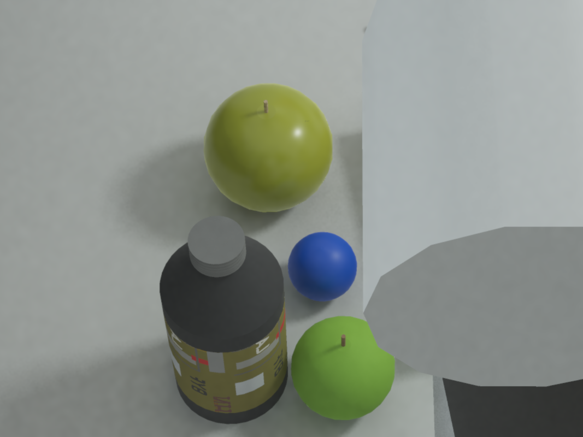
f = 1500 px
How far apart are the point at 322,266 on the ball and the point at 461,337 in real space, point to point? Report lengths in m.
0.396 m

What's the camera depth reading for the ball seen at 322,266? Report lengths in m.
0.904 m

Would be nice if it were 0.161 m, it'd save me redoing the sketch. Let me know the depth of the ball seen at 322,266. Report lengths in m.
0.904 m

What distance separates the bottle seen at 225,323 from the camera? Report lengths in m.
0.8 m

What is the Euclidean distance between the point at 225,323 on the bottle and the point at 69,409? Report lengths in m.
0.151 m

